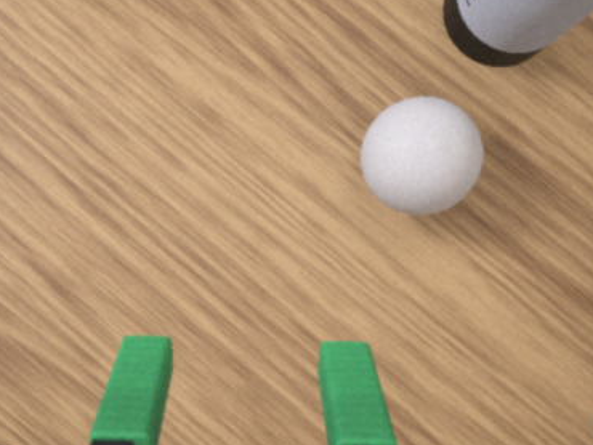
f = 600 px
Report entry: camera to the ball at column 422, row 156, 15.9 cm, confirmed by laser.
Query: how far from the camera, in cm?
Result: 15.9
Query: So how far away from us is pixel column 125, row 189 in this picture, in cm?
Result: 18.3
